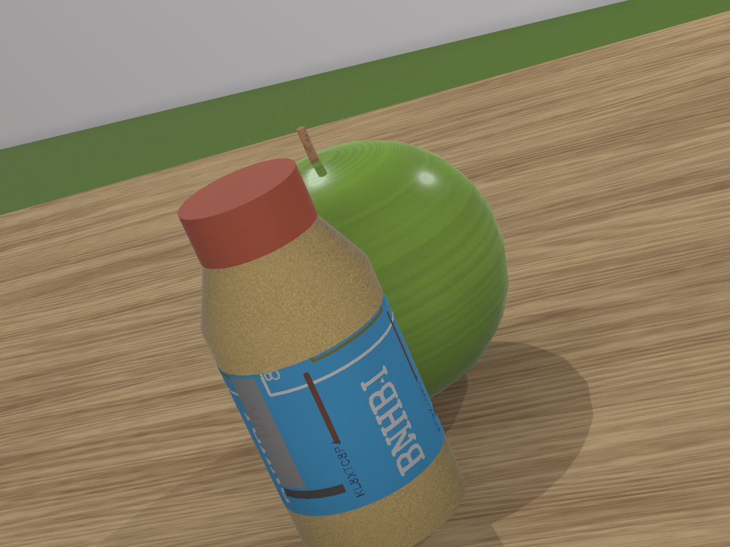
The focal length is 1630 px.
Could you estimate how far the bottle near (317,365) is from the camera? 37.2 centimeters
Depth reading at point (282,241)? 37 centimeters
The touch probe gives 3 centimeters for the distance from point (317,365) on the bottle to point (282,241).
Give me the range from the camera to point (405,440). 39.1 centimeters
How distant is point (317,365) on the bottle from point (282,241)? 3 centimeters
